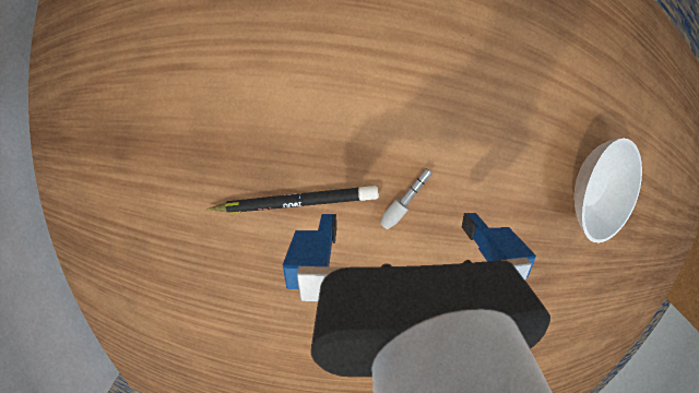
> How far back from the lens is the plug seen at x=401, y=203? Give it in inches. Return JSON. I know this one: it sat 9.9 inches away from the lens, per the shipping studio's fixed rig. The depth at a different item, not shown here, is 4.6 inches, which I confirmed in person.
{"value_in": 9.9}
